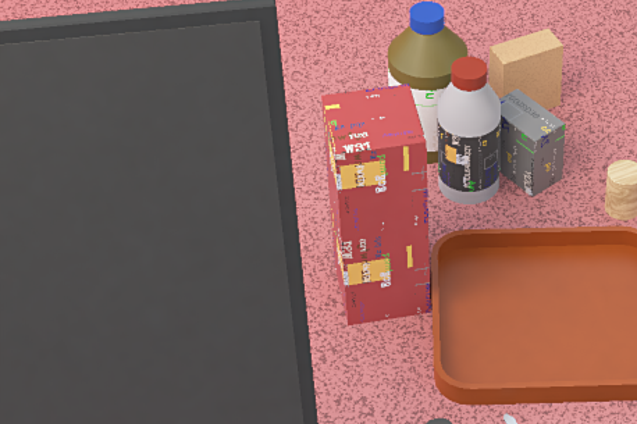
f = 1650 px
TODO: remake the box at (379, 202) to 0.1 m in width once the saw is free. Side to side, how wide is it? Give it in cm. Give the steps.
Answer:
Depth ≈ 126.1 cm
Opposite edges: (330, 208), (427, 200)
Span in pixels = √((427 − 330)² + (208 − 200)²) = 97 px
Physical span = depth × span in pixels ÷ focal length = 126.1 × 97 ÷ 1650 = 7.4 cm
